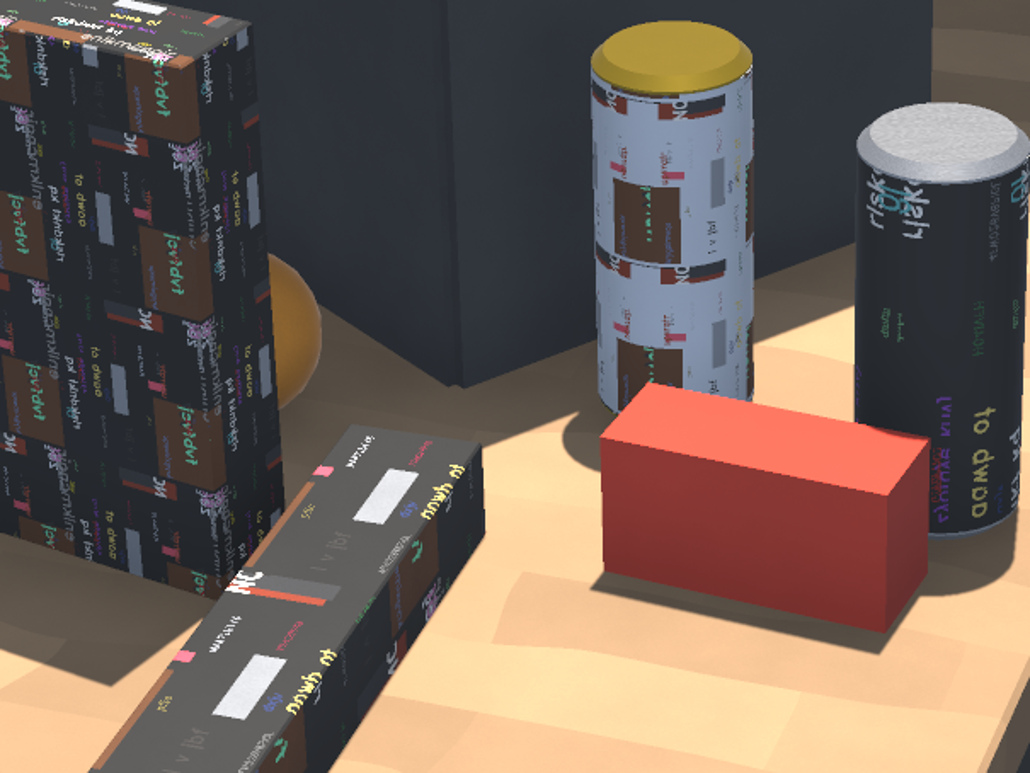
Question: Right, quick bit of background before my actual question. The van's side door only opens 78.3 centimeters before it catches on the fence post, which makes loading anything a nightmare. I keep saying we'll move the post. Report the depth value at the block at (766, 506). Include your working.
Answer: Real size ≈ 10.3 cm
Endpoints: (601, 474), (926, 539)
Size in the image = √((926 − 601)² + (539 − 474)²) = 331 px
Focal length ≈ 3780 px
Distance from the camera = focal length × real size / size in the image = 3780 × 10.3 / 331 = 117.6 cm
